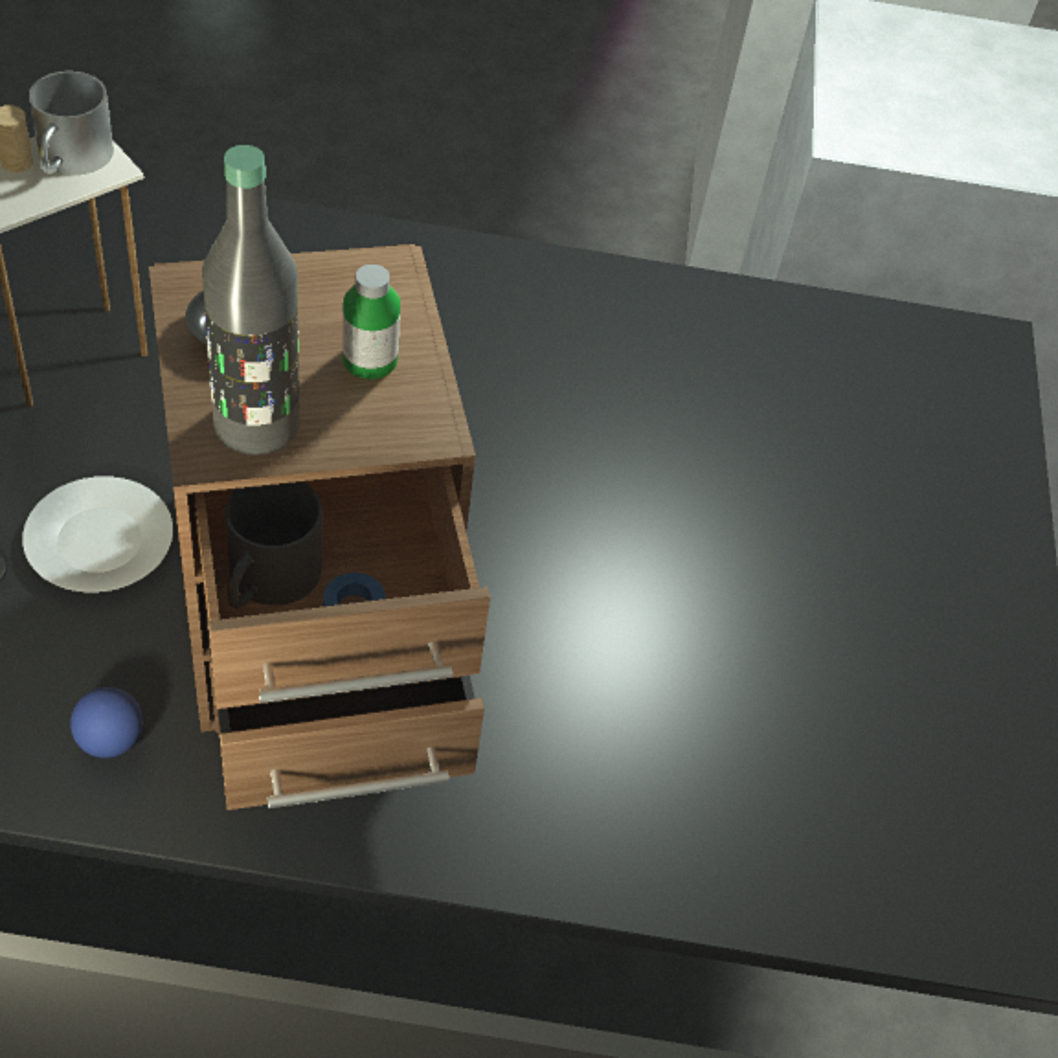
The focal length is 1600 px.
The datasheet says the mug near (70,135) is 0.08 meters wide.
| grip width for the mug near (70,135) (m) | 0.08 |
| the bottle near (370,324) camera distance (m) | 1.43 |
